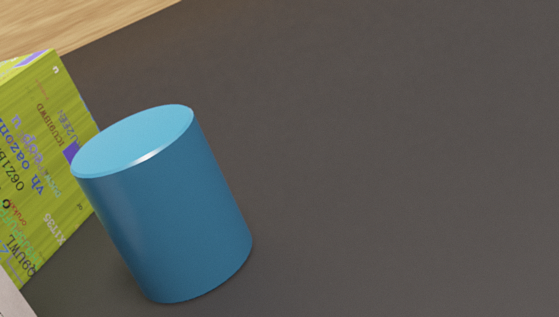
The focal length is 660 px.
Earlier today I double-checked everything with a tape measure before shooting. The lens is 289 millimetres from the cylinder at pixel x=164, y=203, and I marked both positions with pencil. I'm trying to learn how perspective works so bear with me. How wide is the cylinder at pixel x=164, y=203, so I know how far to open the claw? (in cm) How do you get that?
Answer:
Depth ≈ 28.9 cm (from the question)
Endpoints: (108, 234), (223, 177)
Size in the image = √((223 - 108)² + (234 - 177)²) = 128 px
Real size = depth · size in the image / focal length = 28.9 · 128 / 660 = 5.6 cm
